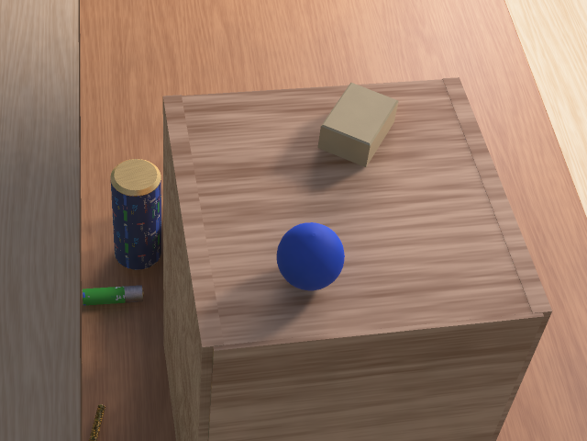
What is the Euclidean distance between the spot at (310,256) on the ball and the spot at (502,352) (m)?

0.177 m

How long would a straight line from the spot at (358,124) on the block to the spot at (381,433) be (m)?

0.251 m

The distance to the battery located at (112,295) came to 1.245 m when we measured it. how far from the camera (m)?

1.245 m

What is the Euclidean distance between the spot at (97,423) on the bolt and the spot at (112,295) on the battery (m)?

0.156 m

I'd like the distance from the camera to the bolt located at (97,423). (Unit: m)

1.148 m

